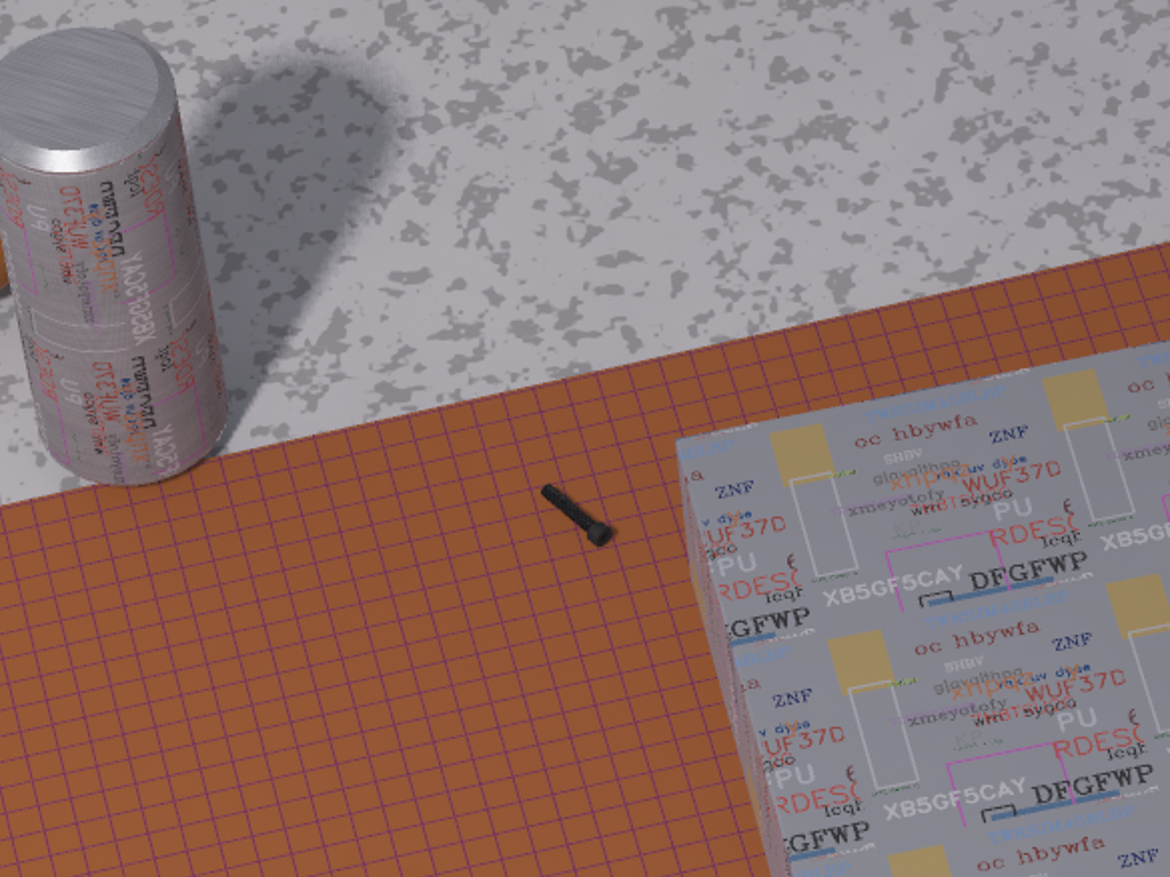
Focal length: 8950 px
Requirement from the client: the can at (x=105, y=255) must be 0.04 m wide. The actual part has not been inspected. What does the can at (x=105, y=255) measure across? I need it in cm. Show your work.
Distance from the camera ~ 239.5 cm
Edge pixels: (9, 273), (200, 239)
Size in the image = sqrt((200 - 9)**2 + (273 - 239)**2) = 194 px
Actual size = distance from the camera * size in the image / focal length = 239.5 * 194 / 8950 = 5.2 cm
